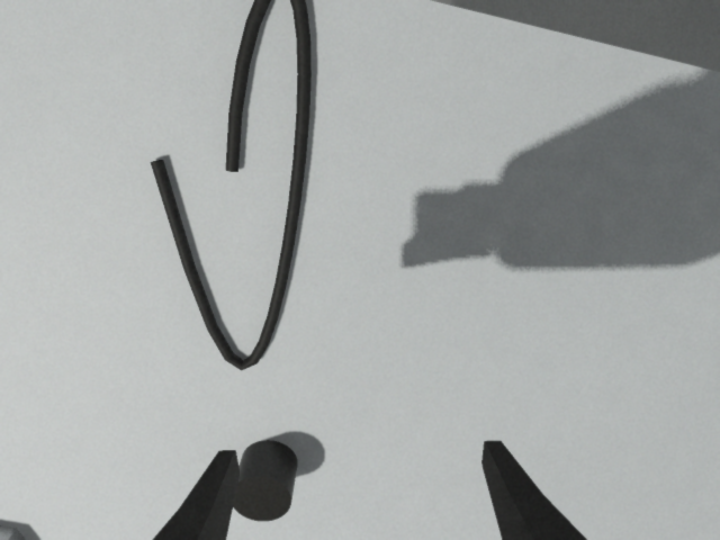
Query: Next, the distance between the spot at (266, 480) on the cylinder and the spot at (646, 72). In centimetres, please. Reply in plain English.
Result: My estimate is 23.4 cm.
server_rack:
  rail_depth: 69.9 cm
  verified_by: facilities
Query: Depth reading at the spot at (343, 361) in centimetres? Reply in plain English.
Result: Depth: 22.1 cm.
